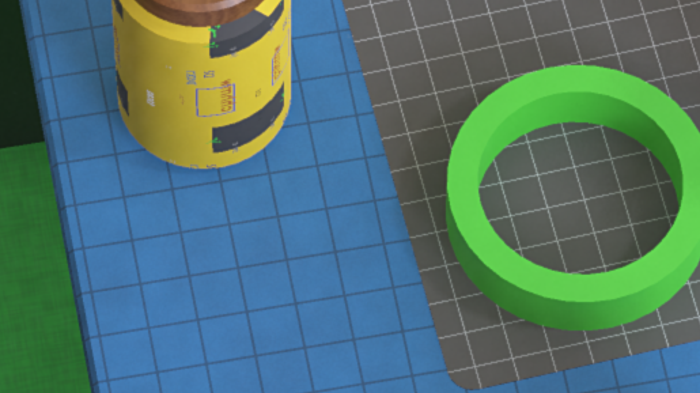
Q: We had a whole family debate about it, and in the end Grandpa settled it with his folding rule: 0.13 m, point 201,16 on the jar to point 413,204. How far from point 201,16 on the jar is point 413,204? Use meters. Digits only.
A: 0.13
